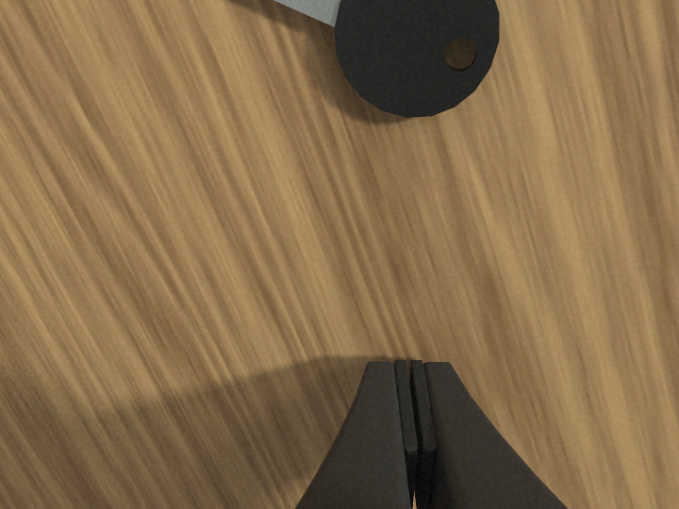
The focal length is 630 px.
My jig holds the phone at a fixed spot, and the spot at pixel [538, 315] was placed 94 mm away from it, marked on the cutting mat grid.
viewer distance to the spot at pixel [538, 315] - 94 mm
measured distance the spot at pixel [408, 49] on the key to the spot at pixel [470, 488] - 53 mm
